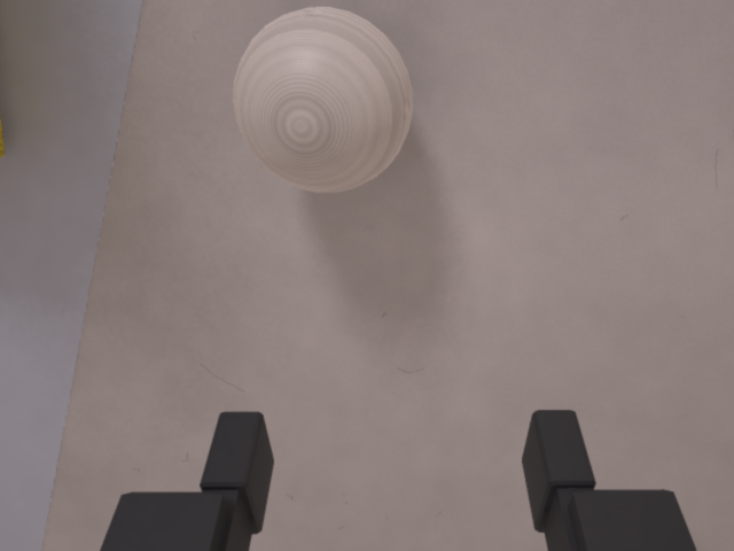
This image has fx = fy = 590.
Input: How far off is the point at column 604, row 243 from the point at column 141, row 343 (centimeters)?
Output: ~16.2 cm
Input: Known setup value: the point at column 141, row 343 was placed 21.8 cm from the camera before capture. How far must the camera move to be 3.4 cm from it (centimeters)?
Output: That would be 18.4 cm.
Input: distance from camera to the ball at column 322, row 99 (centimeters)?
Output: The camera is 12.2 cm from the ball at column 322, row 99.
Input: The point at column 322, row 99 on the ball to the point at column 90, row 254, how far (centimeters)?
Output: 11.9 cm
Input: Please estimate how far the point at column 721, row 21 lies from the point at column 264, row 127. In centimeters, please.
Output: 11.2 cm
